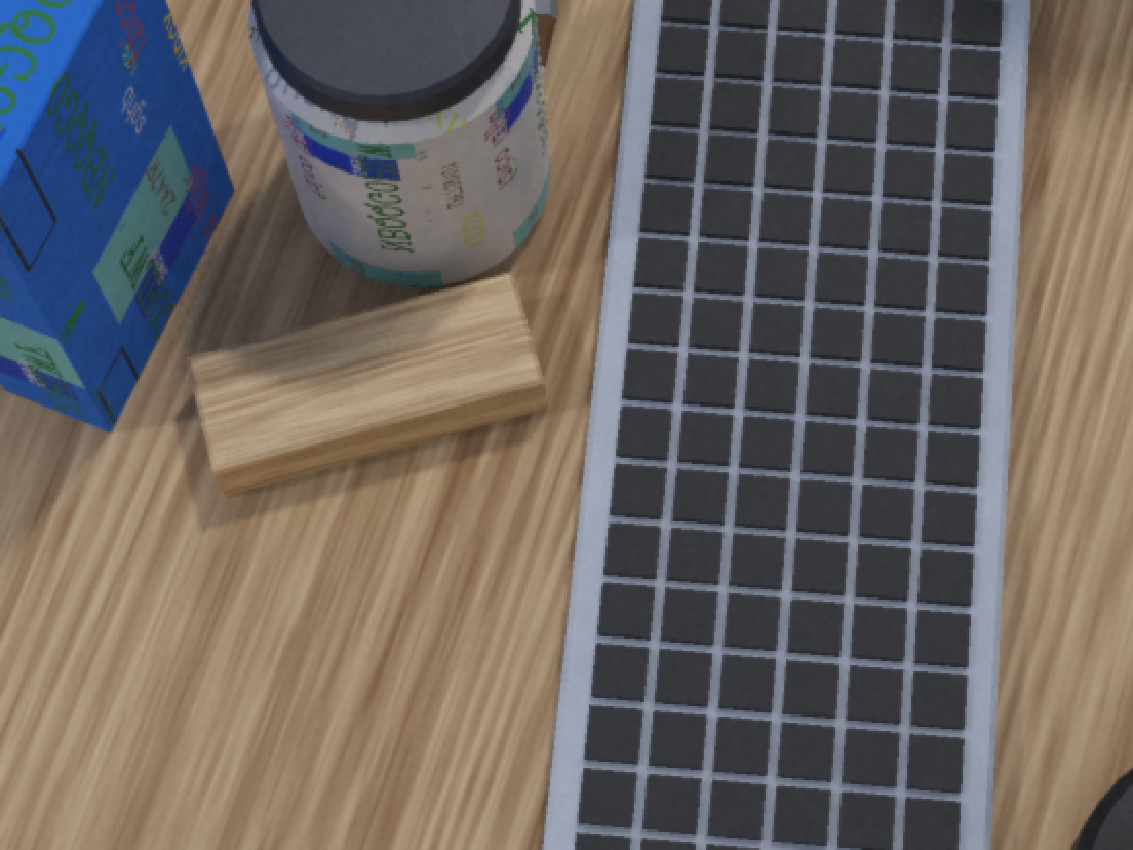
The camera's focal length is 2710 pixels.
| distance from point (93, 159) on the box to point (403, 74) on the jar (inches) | 3.5 |
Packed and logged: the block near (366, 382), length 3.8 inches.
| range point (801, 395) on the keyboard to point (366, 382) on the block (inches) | 4.9 |
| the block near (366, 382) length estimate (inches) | 3.8 |
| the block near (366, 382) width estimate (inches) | 1.6 |
